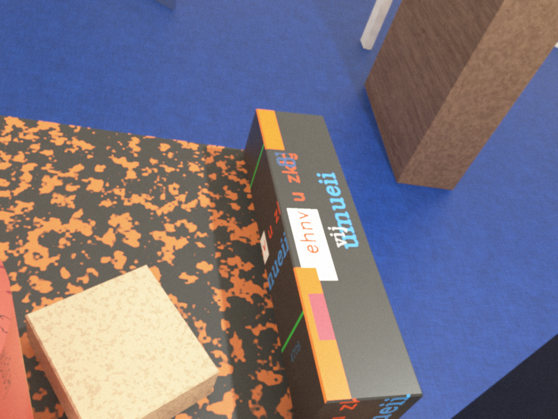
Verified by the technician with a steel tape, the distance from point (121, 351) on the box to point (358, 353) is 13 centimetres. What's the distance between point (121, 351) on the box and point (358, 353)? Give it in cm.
13 cm
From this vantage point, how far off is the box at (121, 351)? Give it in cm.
Roughly 28.2 cm
